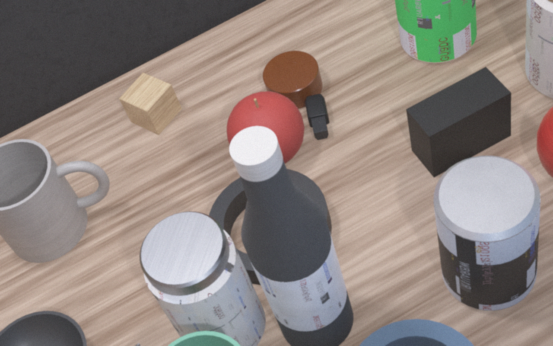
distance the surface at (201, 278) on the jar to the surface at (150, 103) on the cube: 282 mm
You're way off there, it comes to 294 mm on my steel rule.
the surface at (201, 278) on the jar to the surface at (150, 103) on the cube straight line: 294 mm
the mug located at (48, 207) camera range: 808 mm
